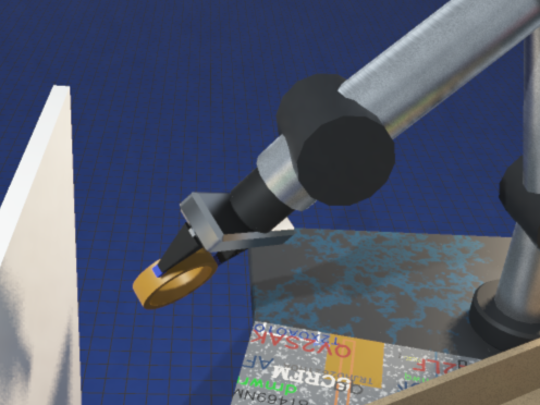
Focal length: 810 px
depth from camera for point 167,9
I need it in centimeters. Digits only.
428

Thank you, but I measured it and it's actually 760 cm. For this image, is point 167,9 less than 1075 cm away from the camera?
yes

